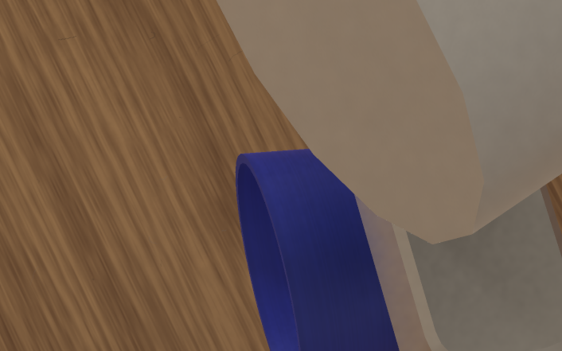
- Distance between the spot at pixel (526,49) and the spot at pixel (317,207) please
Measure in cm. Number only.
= 26.6
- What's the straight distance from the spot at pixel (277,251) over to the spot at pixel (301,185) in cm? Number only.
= 6.8
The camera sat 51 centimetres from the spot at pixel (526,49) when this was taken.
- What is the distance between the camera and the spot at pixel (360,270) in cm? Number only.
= 76.9
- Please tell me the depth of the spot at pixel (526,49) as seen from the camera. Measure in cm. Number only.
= 51
